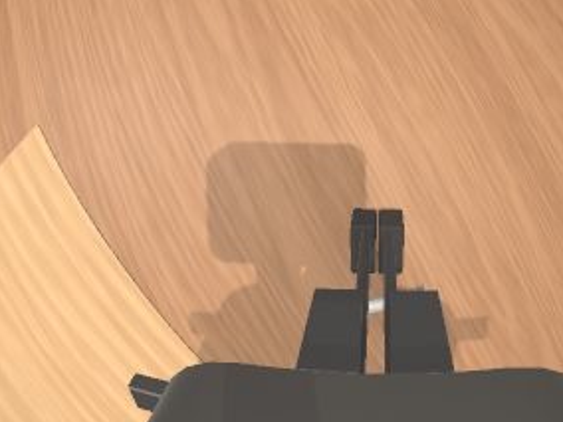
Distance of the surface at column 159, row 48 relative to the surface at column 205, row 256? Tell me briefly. About 105 millimeters apart.
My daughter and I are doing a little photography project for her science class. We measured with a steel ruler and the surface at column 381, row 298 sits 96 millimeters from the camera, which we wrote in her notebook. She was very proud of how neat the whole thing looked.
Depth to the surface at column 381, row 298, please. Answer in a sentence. The depth is 96 millimeters.
